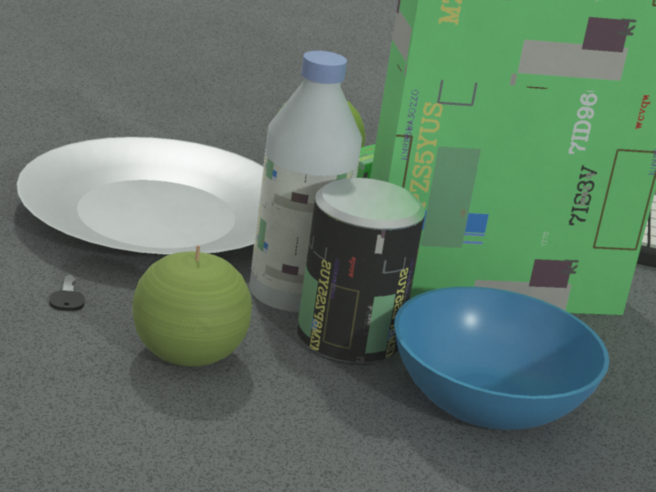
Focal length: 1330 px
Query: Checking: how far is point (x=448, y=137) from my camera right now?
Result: ~931 mm
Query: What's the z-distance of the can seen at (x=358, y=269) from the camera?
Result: ~869 mm
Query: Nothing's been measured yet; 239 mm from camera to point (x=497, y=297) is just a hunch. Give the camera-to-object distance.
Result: ~926 mm
